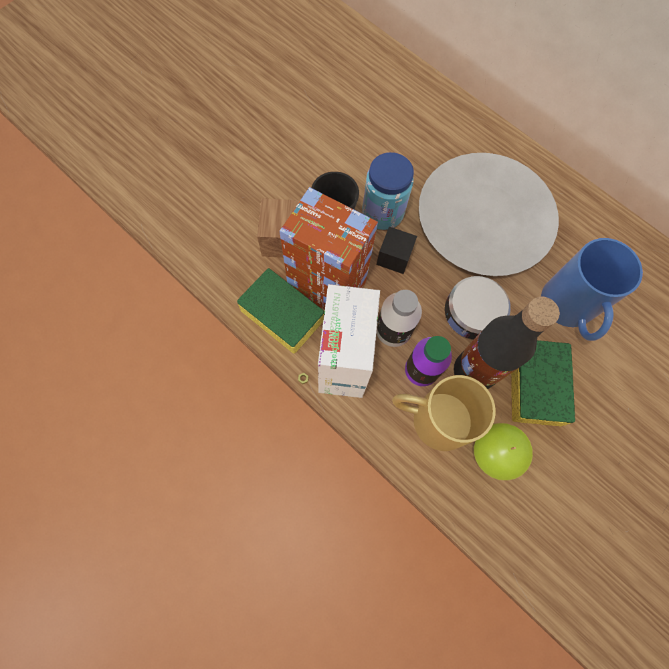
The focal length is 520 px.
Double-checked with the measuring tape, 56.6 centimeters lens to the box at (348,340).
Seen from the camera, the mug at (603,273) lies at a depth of 71.4 centimeters.
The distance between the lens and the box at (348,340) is 56.6 centimeters.
